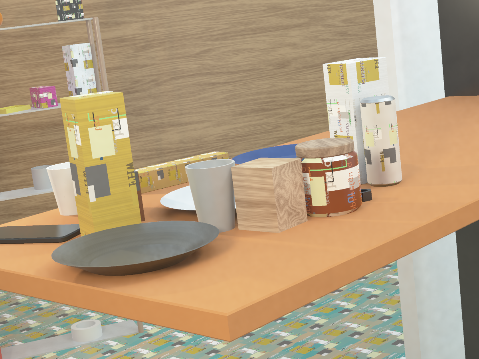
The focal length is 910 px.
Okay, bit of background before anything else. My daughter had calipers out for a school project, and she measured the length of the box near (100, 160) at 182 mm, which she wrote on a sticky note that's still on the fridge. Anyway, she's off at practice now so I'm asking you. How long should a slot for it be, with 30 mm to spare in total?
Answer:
That comes to 212 mm.
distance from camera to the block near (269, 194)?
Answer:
It's 1175 mm away.
